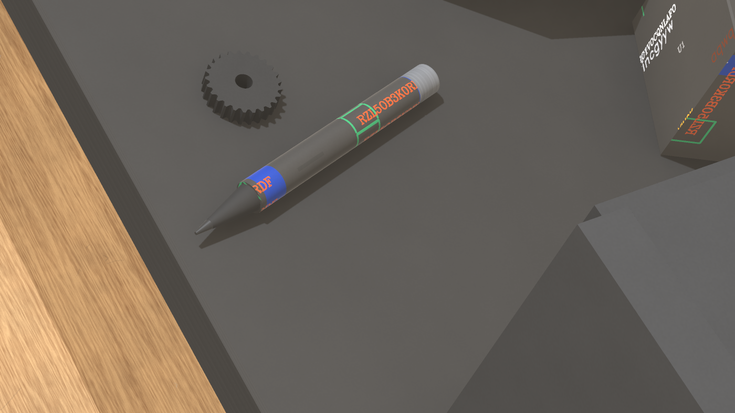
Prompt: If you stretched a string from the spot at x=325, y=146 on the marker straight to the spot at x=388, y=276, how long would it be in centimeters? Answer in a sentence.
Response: My estimate is 5.5 centimeters.

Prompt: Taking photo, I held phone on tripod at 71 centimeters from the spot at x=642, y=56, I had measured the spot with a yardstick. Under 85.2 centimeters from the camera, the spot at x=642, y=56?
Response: yes

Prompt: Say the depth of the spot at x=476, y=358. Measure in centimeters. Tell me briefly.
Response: 60.1 centimeters from the camera.

